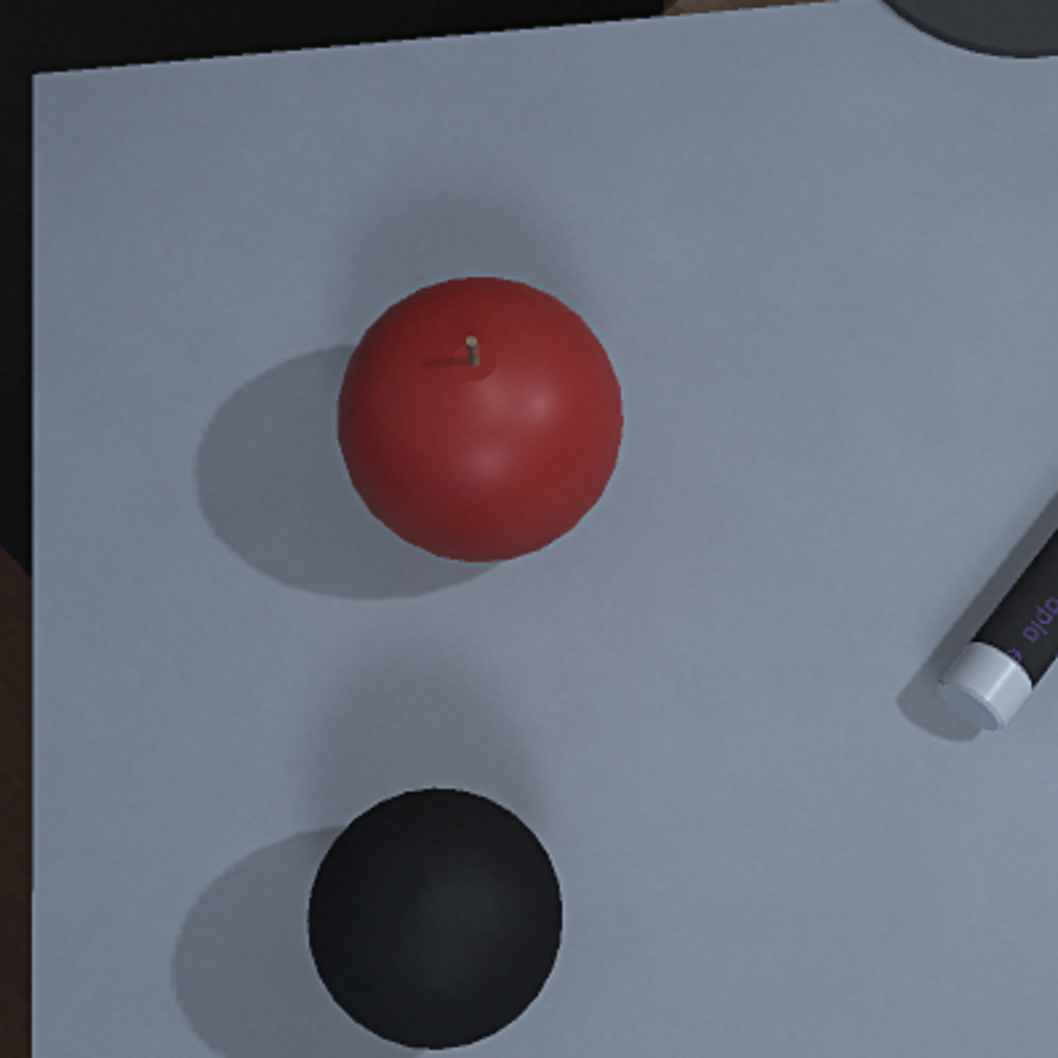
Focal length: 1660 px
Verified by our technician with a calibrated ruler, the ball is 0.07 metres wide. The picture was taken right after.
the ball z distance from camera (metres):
0.442
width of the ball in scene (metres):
0.07
